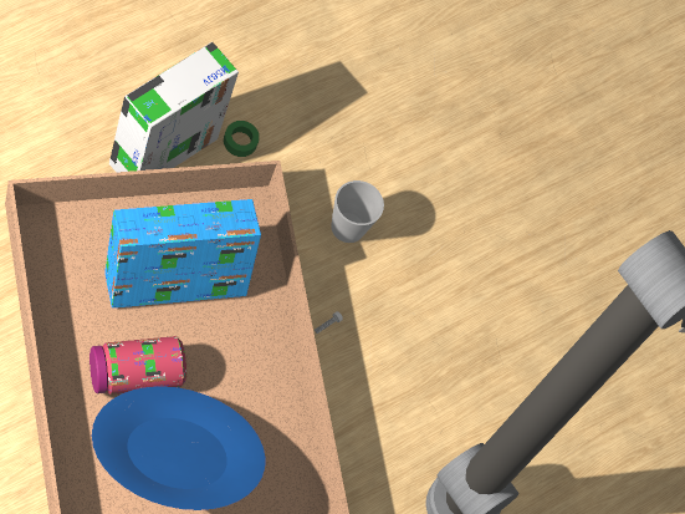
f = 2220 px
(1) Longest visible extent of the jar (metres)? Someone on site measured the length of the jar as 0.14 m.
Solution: 0.14 meters
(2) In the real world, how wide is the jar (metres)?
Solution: 0.07 meters
